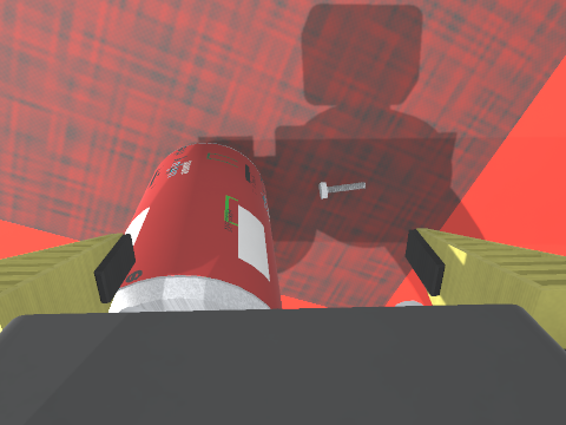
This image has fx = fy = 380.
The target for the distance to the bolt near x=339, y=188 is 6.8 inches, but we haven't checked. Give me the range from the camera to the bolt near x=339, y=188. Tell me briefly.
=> The depth of the bolt near x=339, y=188 is 8.8 inches.
